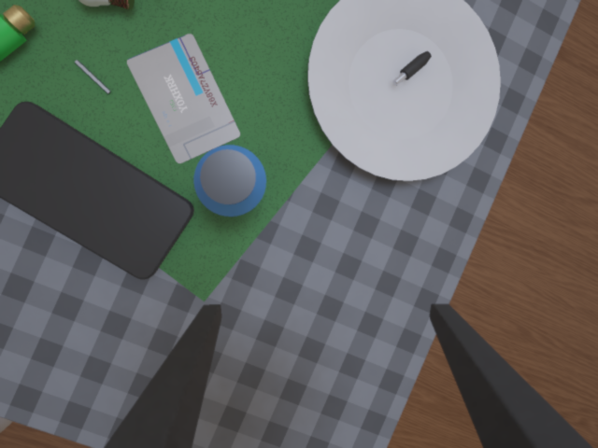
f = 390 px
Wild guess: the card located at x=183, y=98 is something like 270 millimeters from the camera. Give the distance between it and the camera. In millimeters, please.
297 millimeters
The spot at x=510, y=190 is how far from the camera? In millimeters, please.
1152 millimeters
